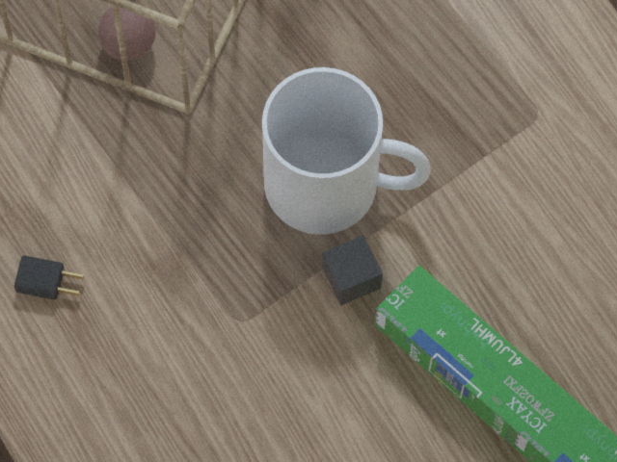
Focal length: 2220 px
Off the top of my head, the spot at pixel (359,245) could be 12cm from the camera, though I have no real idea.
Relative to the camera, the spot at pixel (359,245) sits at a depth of 156cm.
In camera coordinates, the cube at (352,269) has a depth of 156cm.
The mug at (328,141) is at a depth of 162cm.
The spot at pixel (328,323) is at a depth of 158cm.
